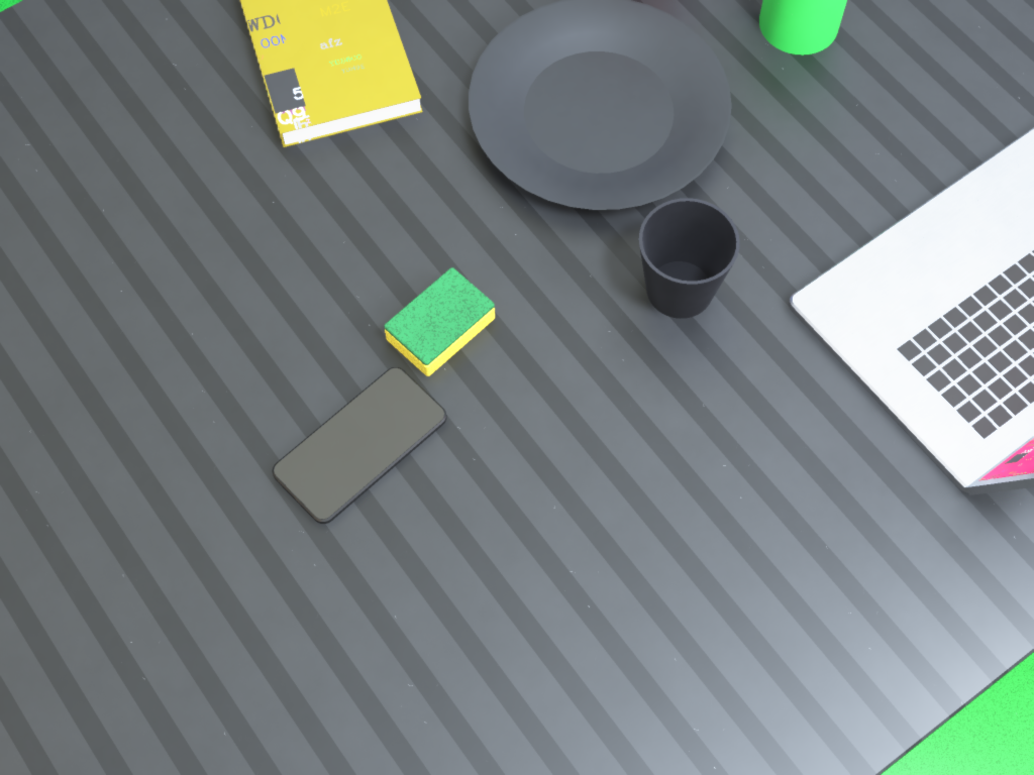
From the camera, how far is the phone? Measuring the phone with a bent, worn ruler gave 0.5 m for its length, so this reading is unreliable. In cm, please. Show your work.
Real span ≈ 15.0 cm
Opposite edges: (295, 499), (423, 388)
Span in pixels = √((423 − 295)² + (499 − 388)²) = 169 px
Focal length ≈ 1490 px
Depth = focal length × real span ÷ span in pixels = 1490 × 15.0 ÷ 169 = 132.2 cm
